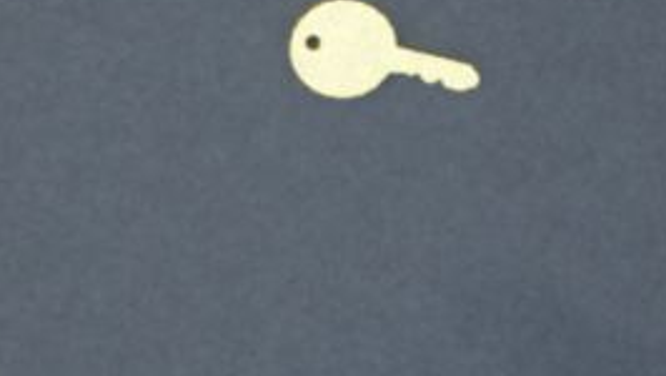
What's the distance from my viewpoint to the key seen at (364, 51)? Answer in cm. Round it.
21 centimetres

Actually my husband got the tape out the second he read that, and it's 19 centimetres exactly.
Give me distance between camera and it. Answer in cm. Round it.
19 centimetres

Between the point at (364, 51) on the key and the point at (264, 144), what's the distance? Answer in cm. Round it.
3 centimetres

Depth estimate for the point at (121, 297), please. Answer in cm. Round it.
23 centimetres

